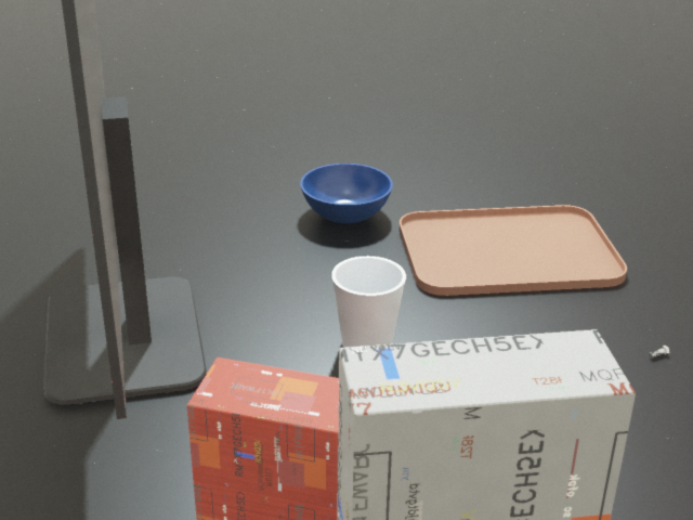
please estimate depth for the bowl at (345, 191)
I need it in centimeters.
Roughly 144.8 cm.

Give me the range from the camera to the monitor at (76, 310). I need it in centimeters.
Roughly 118.4 cm.

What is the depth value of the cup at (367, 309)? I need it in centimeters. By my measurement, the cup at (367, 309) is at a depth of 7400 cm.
Roughly 108.4 cm. The 7400 cm figure must have the wrong number or unit.

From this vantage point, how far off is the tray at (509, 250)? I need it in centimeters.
Roughly 133 cm.

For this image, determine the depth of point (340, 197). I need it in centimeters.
Roughly 144.4 cm.

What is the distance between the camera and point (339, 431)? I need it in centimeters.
Roughly 60.9 cm.

